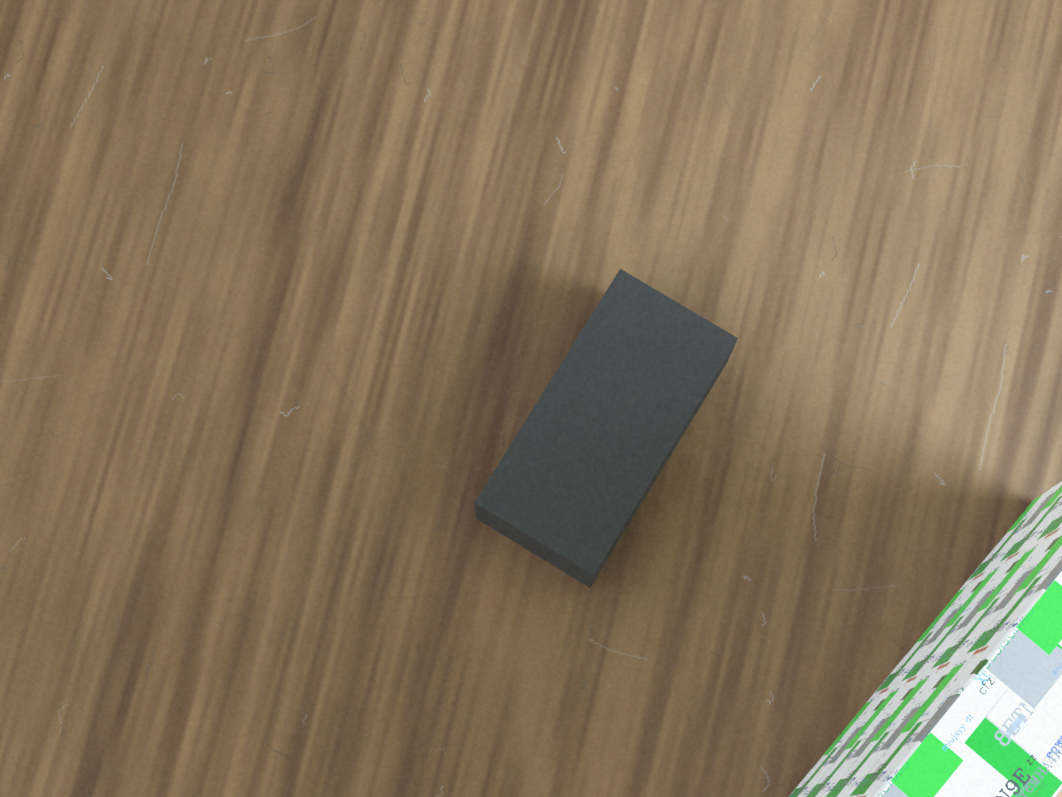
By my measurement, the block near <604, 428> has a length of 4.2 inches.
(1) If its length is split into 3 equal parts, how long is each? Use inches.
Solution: It works out to 1.4 inches.
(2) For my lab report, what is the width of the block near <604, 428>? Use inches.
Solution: 2 inches
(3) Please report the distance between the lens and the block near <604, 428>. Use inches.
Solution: That's 31.1 inches.
